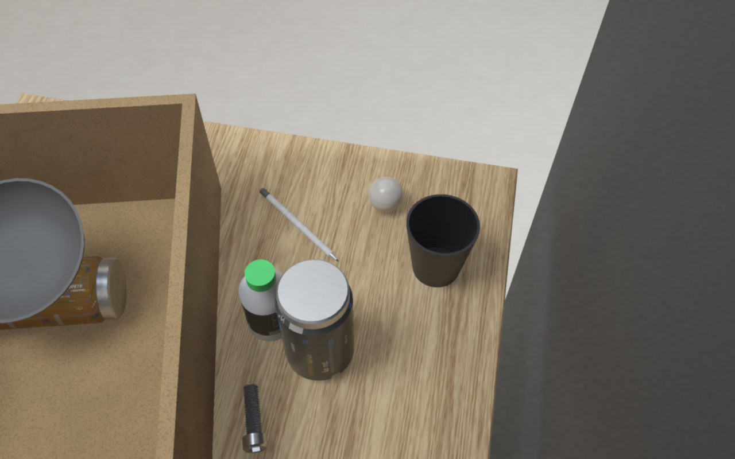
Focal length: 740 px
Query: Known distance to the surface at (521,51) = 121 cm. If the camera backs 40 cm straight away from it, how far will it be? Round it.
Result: 161 cm
